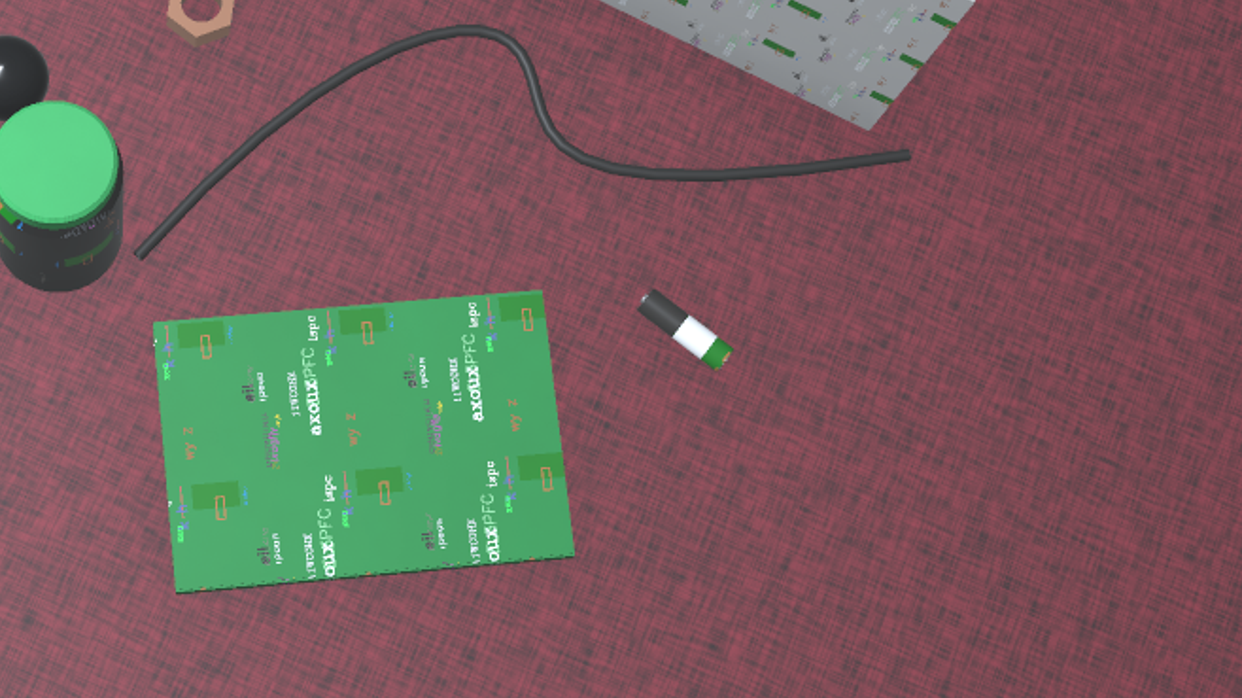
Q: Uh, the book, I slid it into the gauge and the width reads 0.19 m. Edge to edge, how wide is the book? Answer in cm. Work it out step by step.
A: Actual size = 19.0 cm (your figure)
There's nothing to calculate: the width is 19.0 cm.
